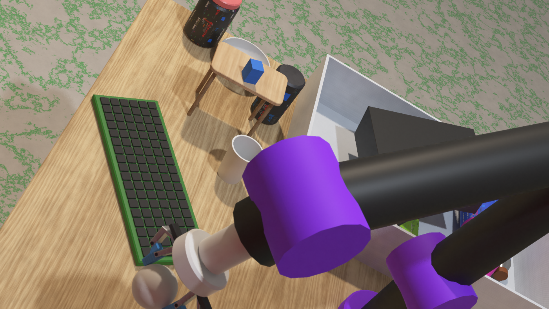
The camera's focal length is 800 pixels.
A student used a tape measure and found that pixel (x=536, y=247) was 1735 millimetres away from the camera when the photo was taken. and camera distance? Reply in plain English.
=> According to the information above, 1735 millimetres.
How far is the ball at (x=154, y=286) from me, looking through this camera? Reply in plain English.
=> 954 millimetres from the camera.
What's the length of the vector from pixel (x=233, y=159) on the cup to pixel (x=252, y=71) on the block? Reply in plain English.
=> I get 169 millimetres.
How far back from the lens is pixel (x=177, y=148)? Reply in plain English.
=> Depth: 1490 millimetres.
